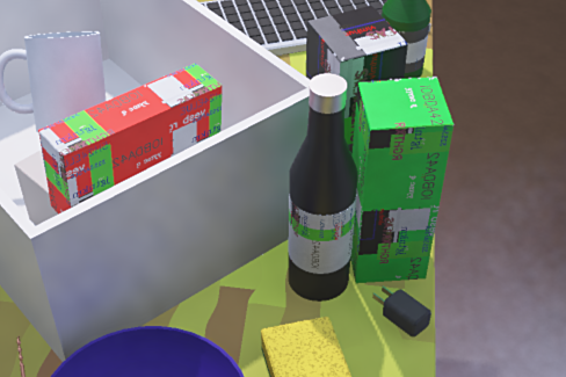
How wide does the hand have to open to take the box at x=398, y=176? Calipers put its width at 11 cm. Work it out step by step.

Physical size ≈ 11.0 cm (as stated)
So the width is 11.0 cm.
